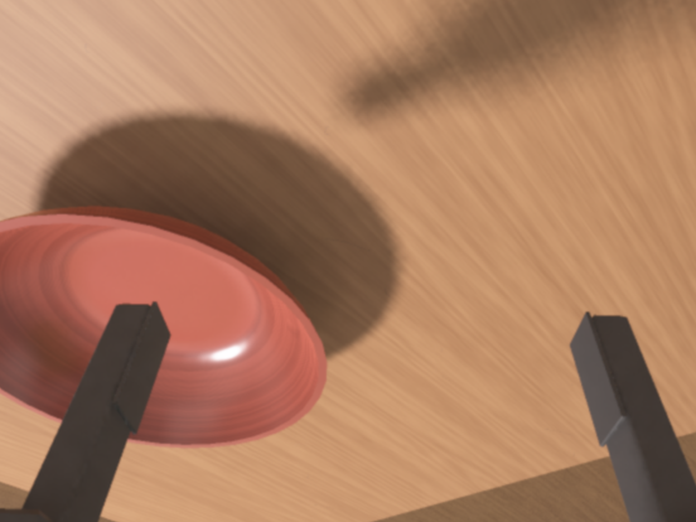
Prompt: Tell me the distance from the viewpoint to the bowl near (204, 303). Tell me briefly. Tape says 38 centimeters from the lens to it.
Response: According to the information above, 38 centimeters.

